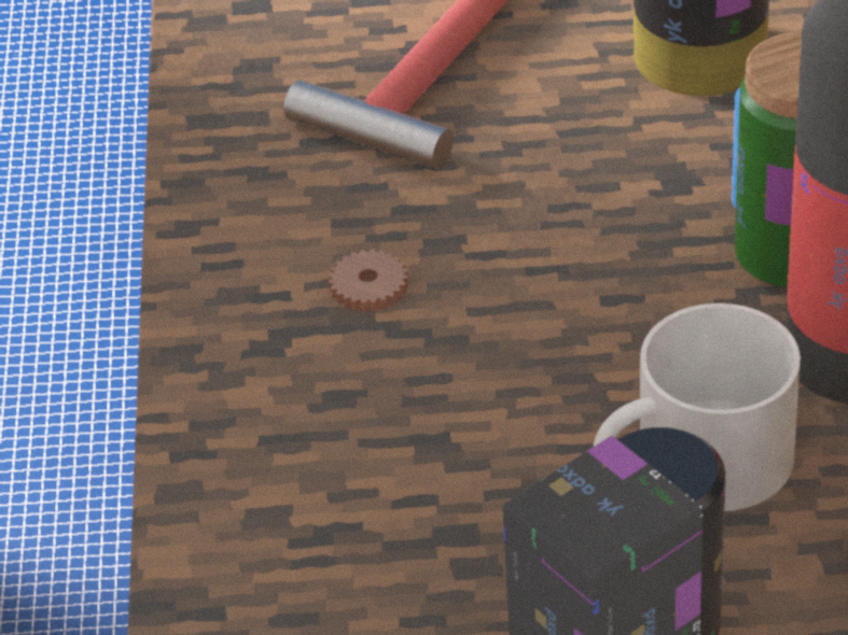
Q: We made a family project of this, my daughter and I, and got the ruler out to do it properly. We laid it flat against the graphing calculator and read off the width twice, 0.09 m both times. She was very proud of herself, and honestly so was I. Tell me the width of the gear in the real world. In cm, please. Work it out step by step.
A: Depth ~ 165.6 cm
Edge pixels: (329, 280), (407, 280)
Size in pixels = 407 - 329 = 78 px
Focal length ~ 2760 px
Physical size = depth * size in pixels / focal length = 165.6 * 78 / 2760 = 4.7 cm
